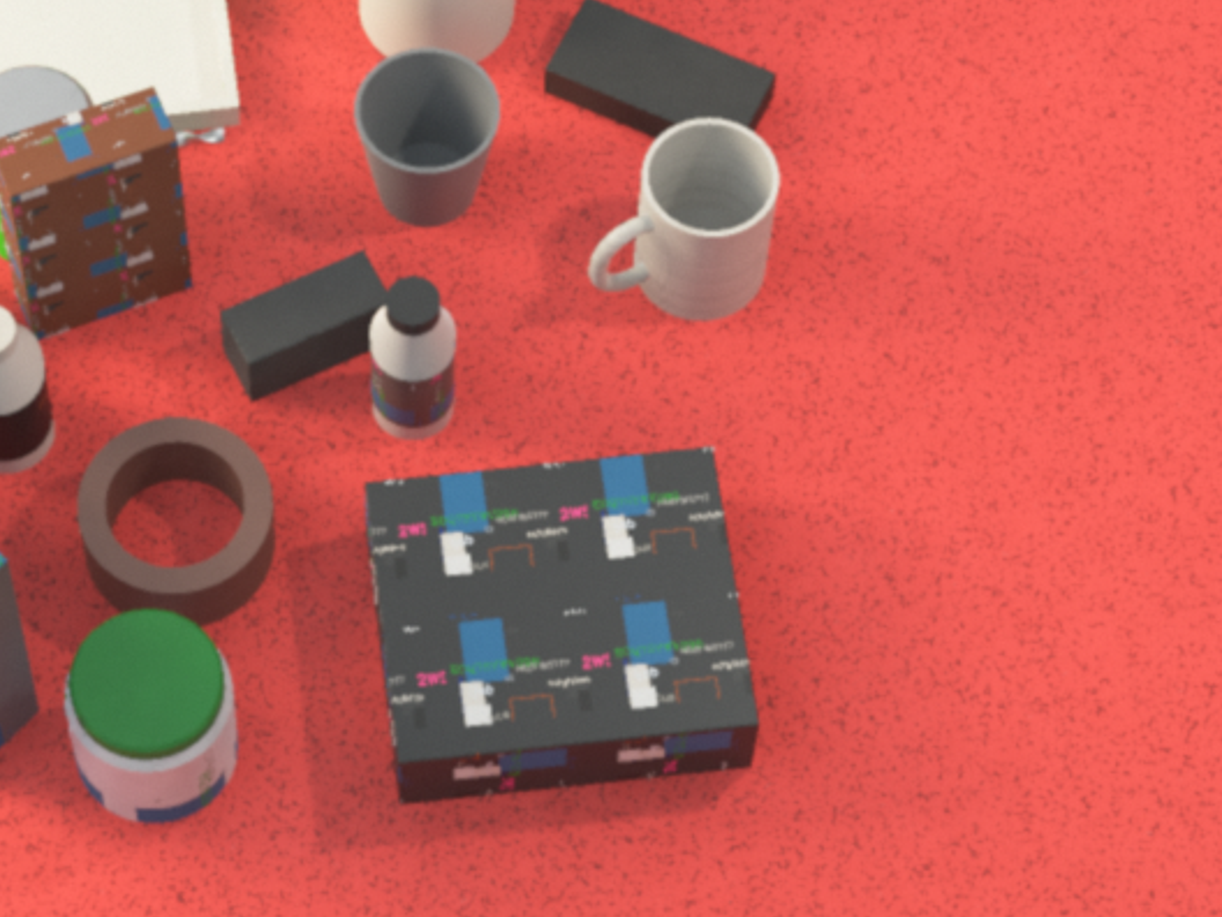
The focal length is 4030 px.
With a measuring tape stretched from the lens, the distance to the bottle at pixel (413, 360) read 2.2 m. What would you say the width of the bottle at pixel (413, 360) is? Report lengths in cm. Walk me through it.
Distance from the camera ≈ 220.0 cm, as given
Edge pixels: (371, 357), (454, 357)
Apparent size = 454 − 371 = 83 px
Real size = distance from the camera × apparent size / focal length = 220.0 × 83 / 4030 = 4.5 cm
